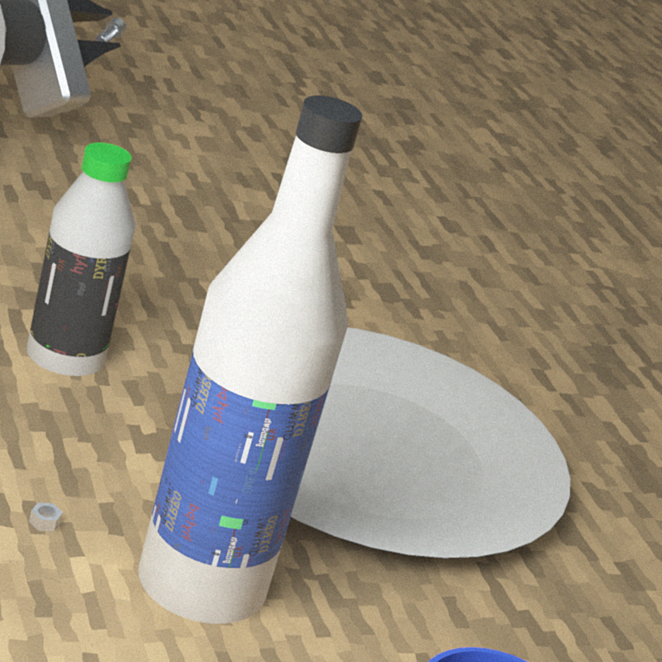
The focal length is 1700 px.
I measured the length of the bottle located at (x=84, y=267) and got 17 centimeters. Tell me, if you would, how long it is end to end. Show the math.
Real size = 17.0 cm (your figure)
No estimate is needed, so the answer is 17.0 cm.
